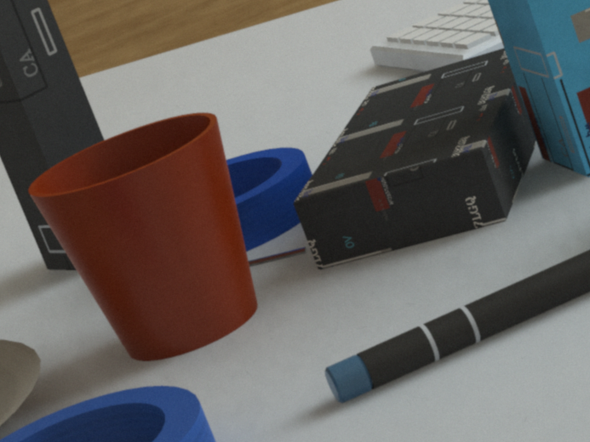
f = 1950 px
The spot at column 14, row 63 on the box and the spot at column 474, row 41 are 0.281 m apart.
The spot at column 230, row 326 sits 0.839 m from the camera.
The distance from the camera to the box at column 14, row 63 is 0.99 m.
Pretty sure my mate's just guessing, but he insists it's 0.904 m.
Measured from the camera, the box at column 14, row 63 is 0.99 m away.
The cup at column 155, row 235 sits 0.812 m from the camera.
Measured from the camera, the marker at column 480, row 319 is 0.719 m away.
